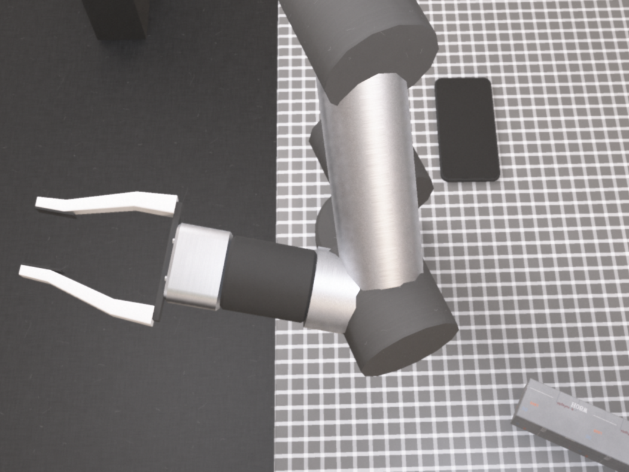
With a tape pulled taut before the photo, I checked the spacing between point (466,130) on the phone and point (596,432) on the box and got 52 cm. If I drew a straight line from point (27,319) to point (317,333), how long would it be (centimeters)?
The 3D distance between point (27,319) and point (317,333) comes to 118.3 cm.

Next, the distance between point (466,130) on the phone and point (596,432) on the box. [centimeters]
Between point (466,130) on the phone and point (596,432) on the box, the distance is 52 cm.

